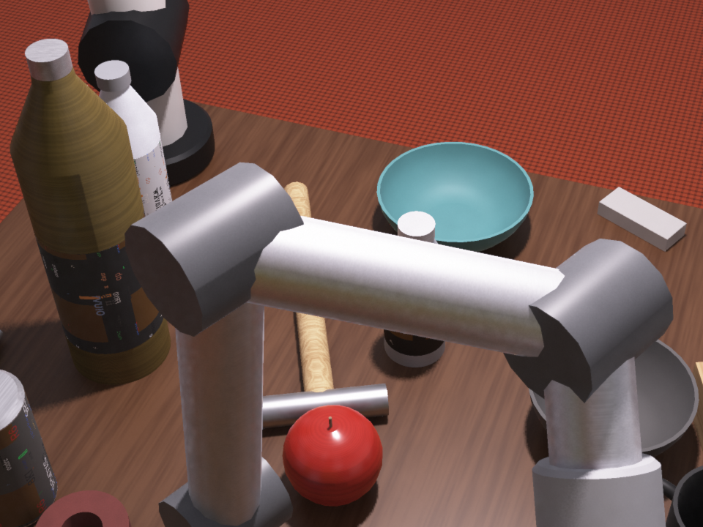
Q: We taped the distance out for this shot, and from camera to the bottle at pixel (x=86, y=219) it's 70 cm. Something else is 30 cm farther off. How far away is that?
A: 100 cm
